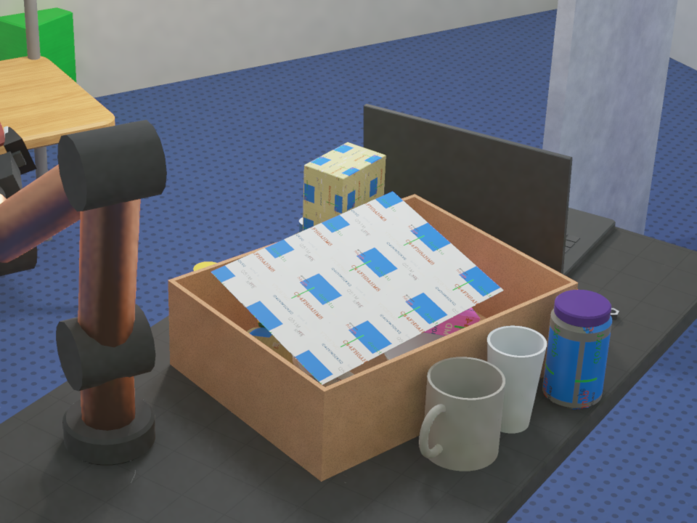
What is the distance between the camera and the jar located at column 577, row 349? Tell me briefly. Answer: Maybe 1.8 m.
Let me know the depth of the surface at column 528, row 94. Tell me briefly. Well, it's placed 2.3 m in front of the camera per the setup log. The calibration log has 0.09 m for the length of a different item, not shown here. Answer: Based on your figure, 2.3 m.
